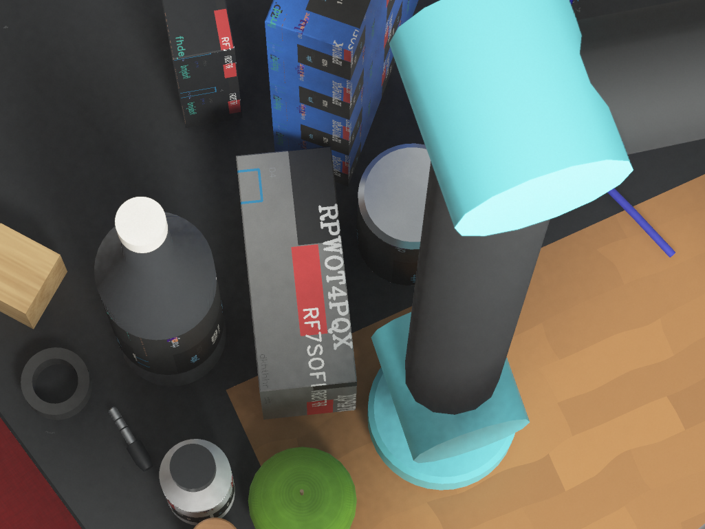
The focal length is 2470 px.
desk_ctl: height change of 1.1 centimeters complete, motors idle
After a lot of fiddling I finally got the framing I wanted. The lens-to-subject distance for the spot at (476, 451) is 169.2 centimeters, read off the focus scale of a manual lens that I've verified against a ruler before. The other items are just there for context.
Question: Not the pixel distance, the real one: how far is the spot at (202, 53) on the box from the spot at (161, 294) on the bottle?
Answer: ~19.2 centimeters

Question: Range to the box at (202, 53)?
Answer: ~163.8 centimeters

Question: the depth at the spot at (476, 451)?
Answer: 169.2 centimeters

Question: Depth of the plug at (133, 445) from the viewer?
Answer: ~171.5 centimeters

